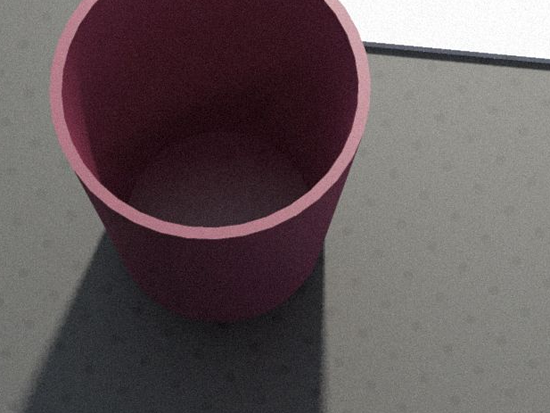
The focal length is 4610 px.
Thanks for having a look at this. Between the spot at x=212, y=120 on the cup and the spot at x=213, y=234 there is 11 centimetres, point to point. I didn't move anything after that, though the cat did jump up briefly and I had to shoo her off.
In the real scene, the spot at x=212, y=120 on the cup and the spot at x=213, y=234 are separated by 11 centimetres, point to point.
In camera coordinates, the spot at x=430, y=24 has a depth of 126 centimetres.
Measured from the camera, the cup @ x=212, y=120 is 124 centimetres away.
